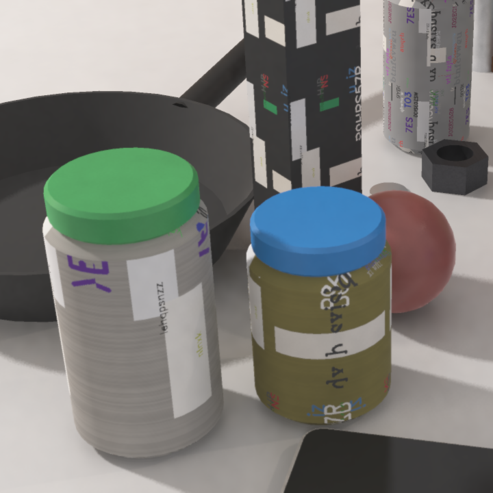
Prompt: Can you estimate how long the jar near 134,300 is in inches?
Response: I make the jar near 134,300 about 5.5 in.

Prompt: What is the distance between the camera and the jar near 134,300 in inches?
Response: Depth: 19.9 in.

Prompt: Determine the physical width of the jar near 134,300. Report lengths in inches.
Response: I'd put it at 2.7 in.

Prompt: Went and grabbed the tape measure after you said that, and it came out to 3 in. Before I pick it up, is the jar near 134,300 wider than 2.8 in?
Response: yep

